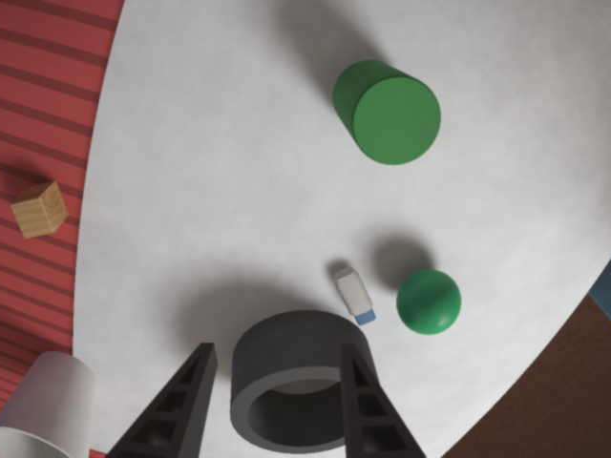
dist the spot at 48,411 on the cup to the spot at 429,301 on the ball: 24.4 cm
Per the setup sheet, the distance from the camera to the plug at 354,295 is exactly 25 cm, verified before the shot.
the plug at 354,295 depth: 25 cm
